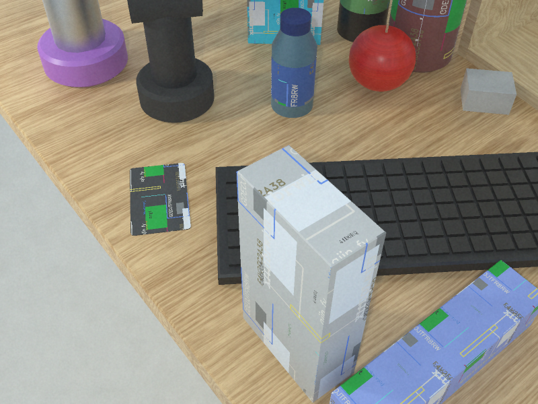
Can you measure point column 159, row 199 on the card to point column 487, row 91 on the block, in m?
0.359 metres
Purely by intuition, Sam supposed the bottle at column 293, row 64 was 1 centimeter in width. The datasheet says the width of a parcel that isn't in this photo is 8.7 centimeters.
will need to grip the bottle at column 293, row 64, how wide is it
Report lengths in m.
0.044 metres
